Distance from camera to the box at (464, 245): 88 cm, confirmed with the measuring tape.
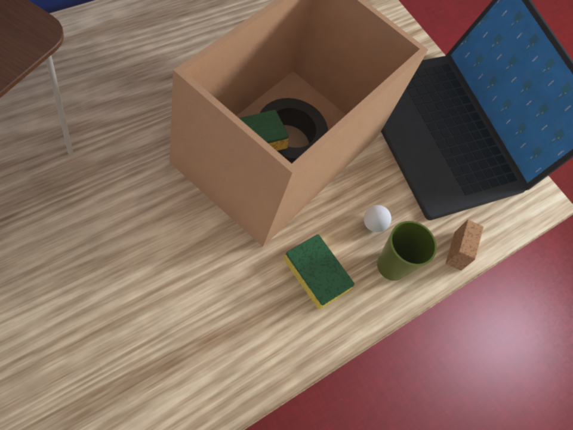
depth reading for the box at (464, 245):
88 cm
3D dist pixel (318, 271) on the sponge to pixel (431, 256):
15.8 cm
